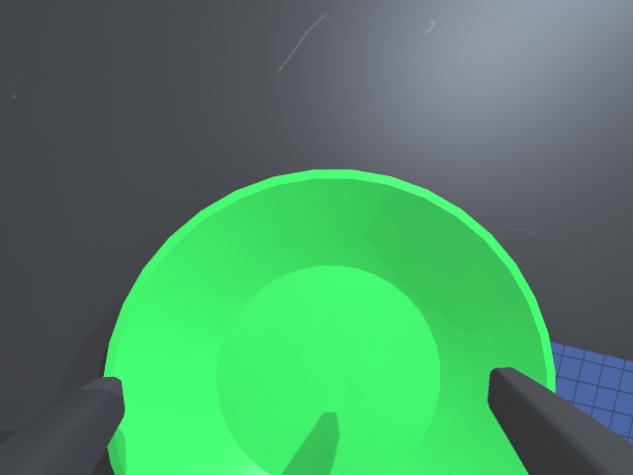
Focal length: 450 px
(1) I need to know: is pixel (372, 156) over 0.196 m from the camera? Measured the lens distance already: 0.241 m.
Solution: yep
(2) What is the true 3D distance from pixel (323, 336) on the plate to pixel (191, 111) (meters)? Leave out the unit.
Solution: 0.137
